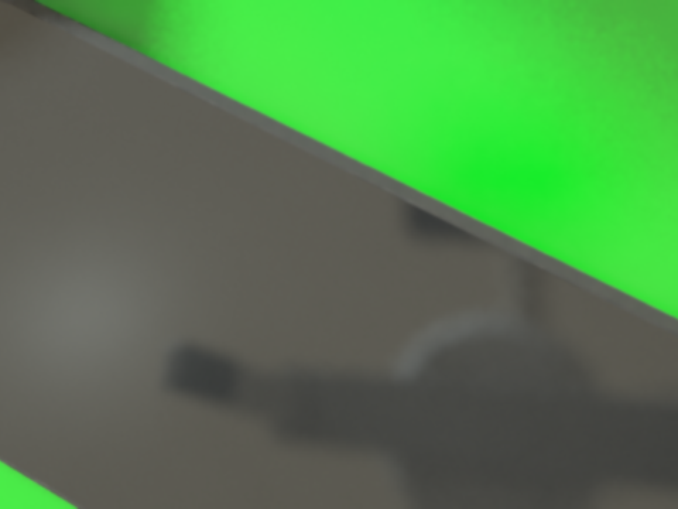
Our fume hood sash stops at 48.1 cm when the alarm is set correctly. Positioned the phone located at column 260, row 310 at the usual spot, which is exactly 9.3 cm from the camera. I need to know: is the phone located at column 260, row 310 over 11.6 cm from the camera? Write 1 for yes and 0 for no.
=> 0
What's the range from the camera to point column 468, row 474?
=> 9 cm
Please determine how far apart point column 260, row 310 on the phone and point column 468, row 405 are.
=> 2.6 cm
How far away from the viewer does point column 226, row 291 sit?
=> 9.4 cm
